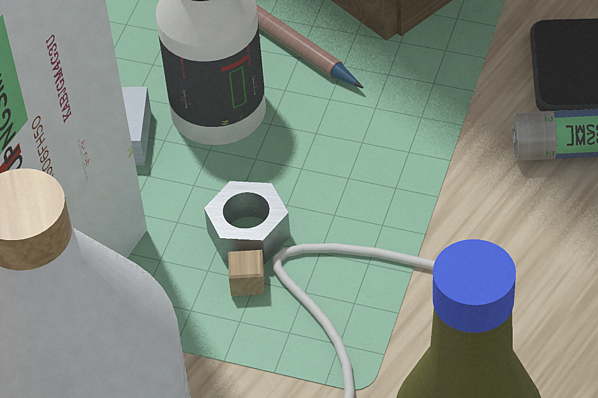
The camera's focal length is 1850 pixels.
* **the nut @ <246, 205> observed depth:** 98.1 centimetres.
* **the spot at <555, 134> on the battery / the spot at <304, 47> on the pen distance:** 15.8 centimetres.
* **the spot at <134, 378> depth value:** 63.3 centimetres.
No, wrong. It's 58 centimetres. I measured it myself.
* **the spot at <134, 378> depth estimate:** 58 centimetres.
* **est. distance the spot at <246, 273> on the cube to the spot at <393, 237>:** 7.8 centimetres.
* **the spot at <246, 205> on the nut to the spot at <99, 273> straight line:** 33.1 centimetres.
